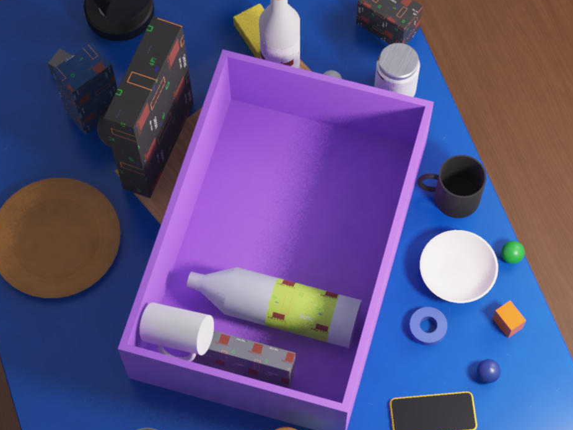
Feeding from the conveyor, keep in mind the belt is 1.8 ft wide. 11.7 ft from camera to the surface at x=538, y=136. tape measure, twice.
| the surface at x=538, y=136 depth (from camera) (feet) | 11.7 |
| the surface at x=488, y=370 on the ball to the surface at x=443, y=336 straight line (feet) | 0.4 |
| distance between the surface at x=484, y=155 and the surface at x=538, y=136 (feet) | 0.5 |
